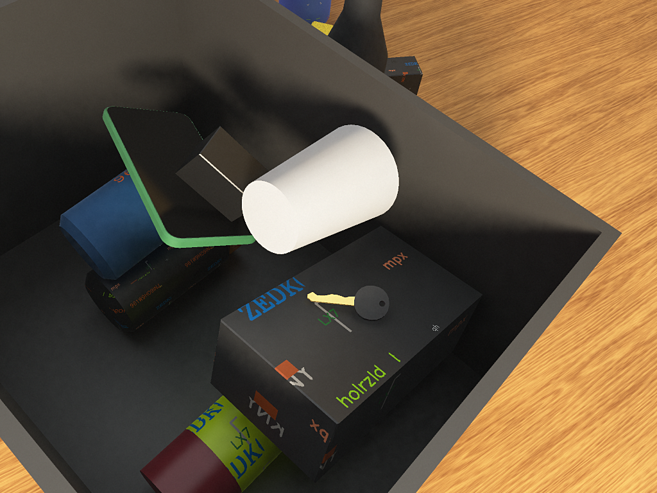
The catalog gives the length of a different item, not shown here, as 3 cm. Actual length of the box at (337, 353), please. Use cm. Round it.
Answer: My estimate is 18 cm.
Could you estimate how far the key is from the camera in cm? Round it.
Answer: The camera is 40 cm from the key.
